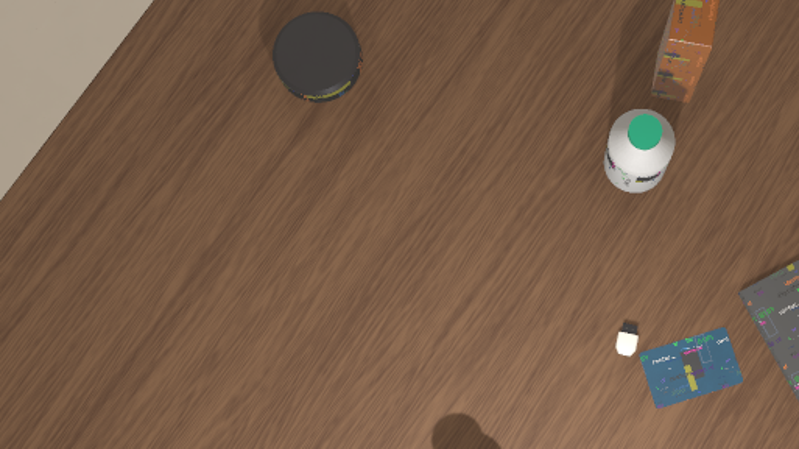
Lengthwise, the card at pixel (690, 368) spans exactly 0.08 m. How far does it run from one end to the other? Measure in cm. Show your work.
Physical size = 8.0 cm (your figure)
There's nothing to calculate: the length is 8.0 cm.
